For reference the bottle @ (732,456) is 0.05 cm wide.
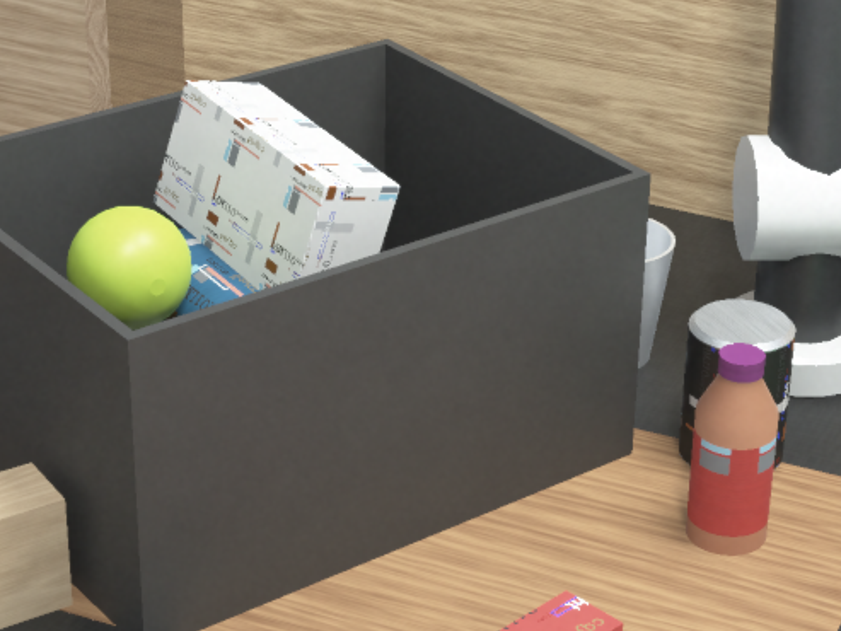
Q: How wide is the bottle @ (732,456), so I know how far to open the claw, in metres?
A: 0.05 cm can't be right. It looks like about 0.05 metres.
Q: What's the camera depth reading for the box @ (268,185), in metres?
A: 1.46 metres
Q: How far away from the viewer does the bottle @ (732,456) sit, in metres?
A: 1.46 metres
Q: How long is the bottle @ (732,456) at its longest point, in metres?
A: 0.15 metres
